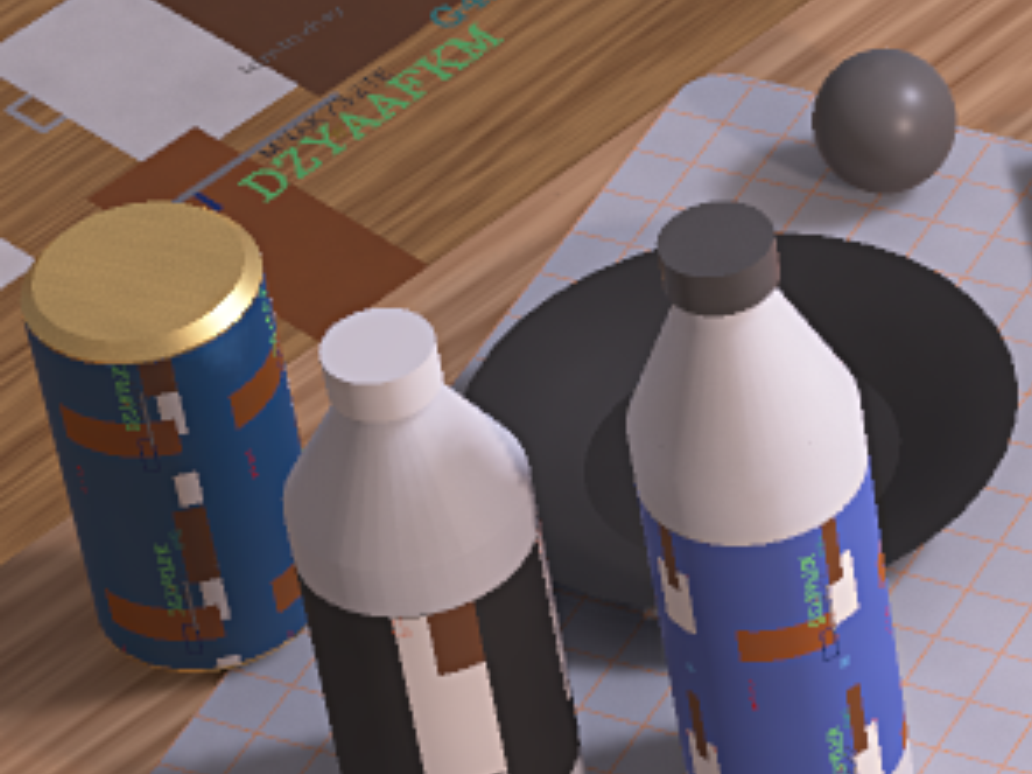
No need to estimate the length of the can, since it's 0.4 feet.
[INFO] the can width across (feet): 0.2
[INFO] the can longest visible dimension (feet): 0.4
